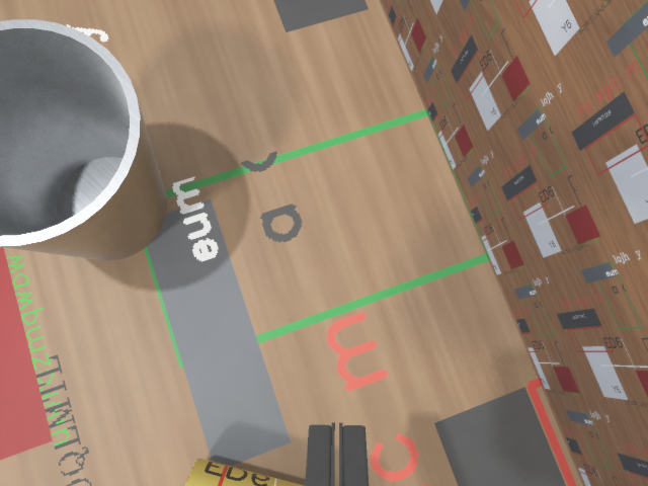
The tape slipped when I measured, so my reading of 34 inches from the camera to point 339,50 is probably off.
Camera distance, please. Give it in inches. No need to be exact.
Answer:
10 inches
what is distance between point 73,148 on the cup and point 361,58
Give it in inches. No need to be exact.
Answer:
5 inches
